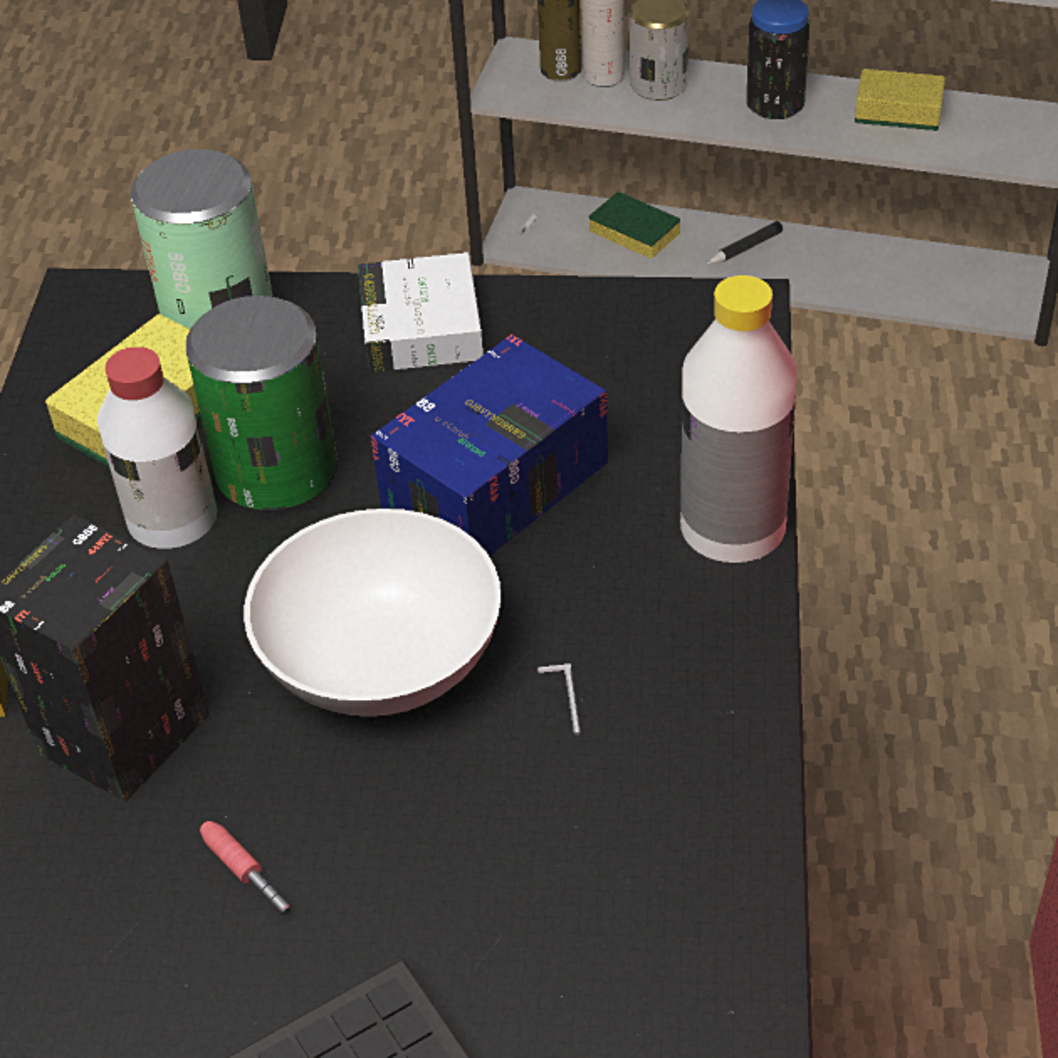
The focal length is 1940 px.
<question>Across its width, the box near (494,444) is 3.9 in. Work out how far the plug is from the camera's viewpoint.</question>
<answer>roughly 29.5 in</answer>
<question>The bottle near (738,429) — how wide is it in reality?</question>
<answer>roughly 1.8 in</answer>
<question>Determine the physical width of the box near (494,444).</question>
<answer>3.9 in</answer>
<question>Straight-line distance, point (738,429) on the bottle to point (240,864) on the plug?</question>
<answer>roughly 10.5 in</answer>
